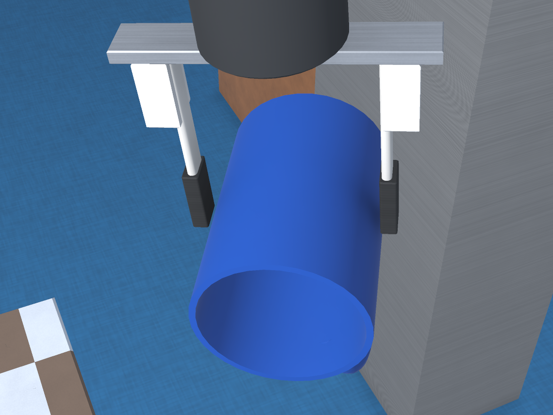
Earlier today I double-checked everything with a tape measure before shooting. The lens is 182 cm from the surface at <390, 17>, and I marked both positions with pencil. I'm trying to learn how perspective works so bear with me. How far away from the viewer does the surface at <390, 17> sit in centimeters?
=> 182
